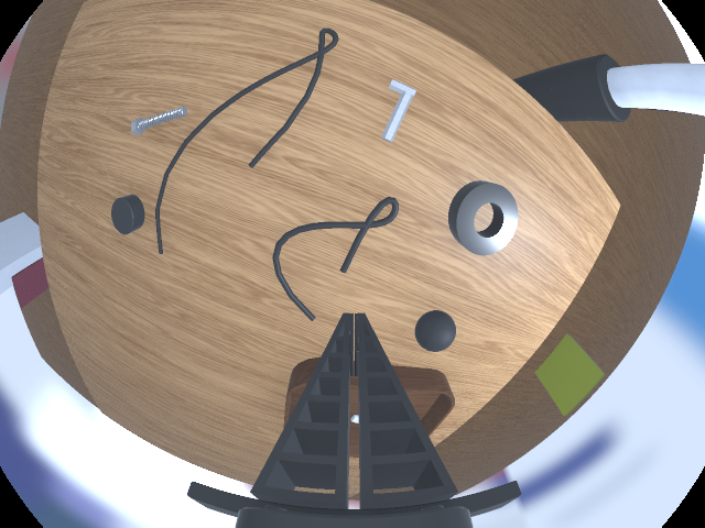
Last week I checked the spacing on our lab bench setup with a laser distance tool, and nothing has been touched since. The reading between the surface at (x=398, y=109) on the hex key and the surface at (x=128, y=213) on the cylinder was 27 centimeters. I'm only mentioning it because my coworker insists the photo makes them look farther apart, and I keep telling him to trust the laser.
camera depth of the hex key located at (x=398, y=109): 17 centimeters
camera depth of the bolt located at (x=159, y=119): 15.5 centimeters
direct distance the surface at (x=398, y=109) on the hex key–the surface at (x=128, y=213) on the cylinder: 27 centimeters
